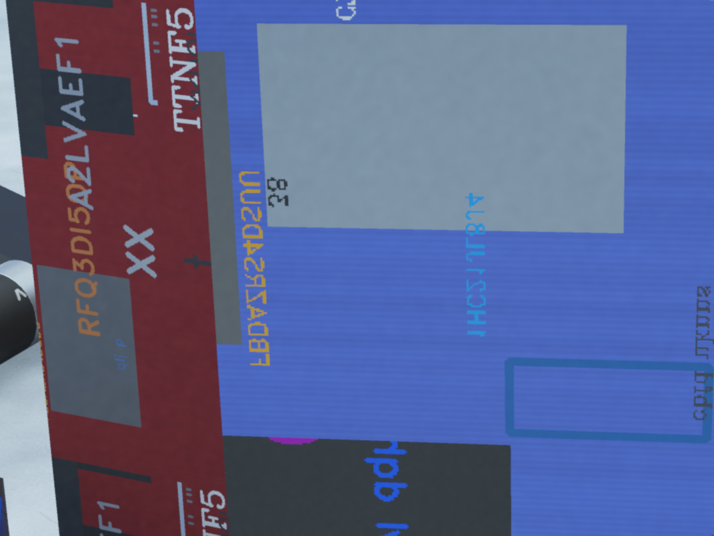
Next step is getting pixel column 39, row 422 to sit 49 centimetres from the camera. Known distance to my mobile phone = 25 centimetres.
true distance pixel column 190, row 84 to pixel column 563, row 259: 18.7 centimetres
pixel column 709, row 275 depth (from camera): 18 centimetres
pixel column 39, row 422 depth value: 56.4 centimetres
